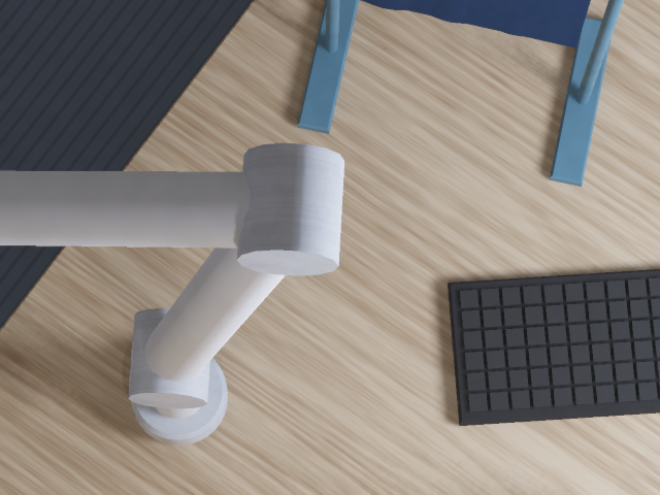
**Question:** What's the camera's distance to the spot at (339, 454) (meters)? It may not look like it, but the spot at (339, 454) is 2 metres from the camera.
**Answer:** 2 metres

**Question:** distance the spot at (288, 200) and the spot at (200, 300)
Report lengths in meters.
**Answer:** 0.2 metres

